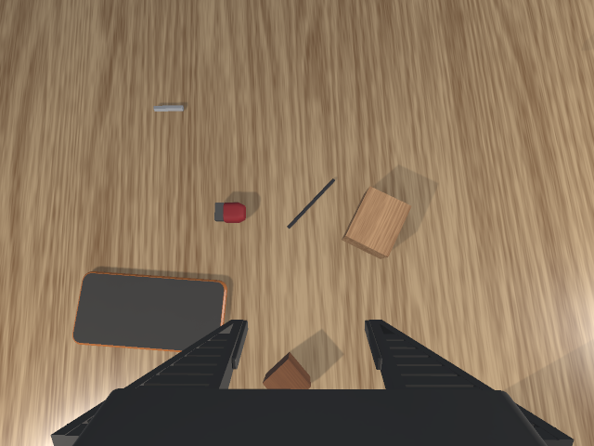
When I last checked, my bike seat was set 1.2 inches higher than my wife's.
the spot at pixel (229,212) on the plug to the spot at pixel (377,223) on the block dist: 5.9 inches
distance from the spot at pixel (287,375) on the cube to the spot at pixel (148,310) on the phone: 6.1 inches
